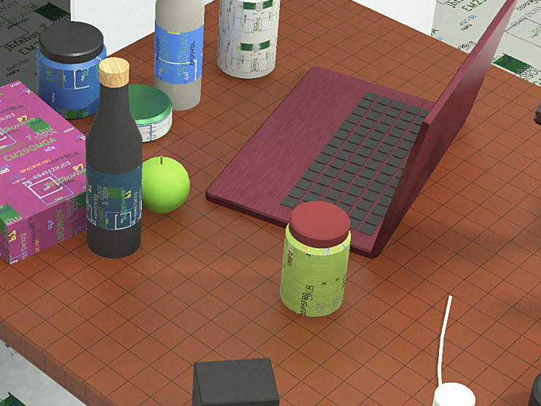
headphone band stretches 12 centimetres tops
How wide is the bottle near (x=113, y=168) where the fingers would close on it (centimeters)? 6 centimetres.
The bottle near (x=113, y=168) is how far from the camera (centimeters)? 143 centimetres.
